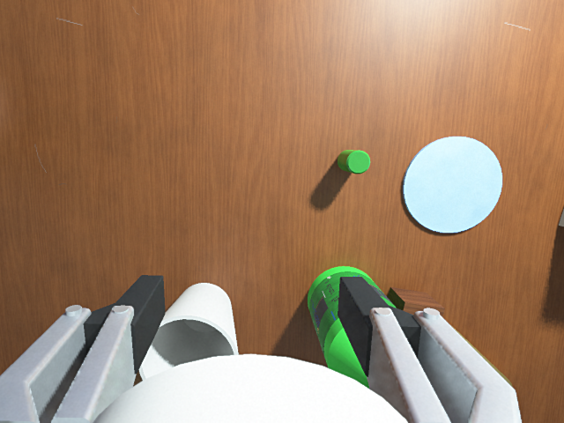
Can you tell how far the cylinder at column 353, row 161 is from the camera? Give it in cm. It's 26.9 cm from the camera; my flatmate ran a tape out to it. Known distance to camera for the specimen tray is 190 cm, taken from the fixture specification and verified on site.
26.9
